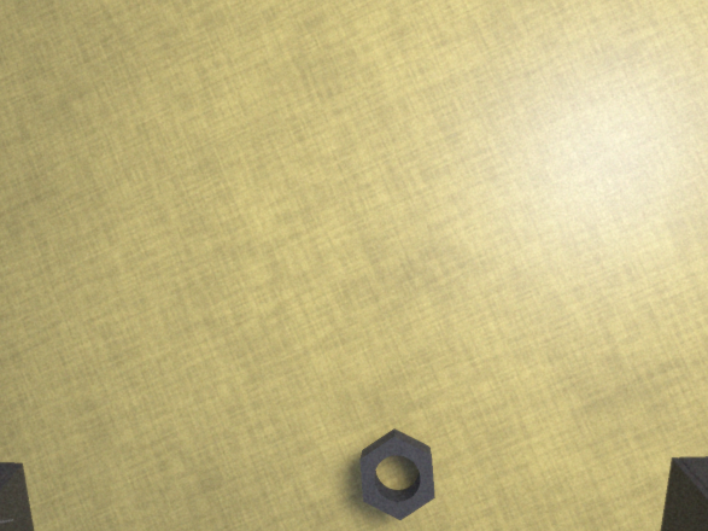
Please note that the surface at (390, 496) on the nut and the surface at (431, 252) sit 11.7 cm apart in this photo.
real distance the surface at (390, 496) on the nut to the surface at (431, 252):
11.7 cm
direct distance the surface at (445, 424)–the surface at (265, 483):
9.3 cm
